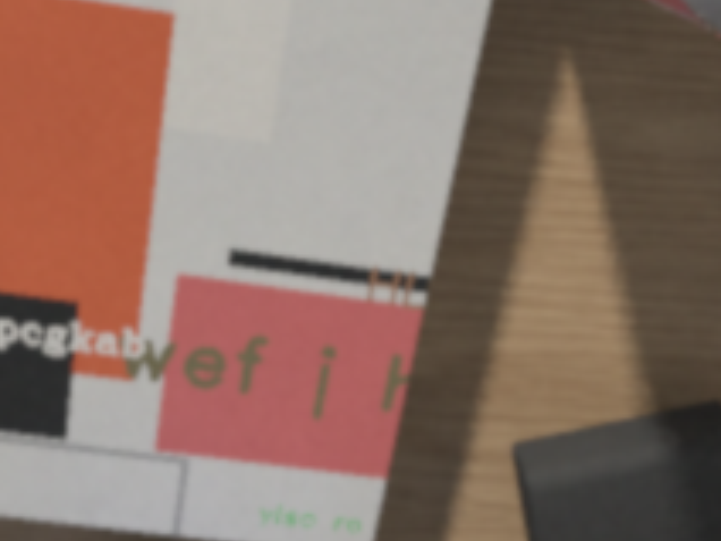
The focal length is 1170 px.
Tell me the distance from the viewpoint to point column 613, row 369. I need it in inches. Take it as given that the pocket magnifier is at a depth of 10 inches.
10
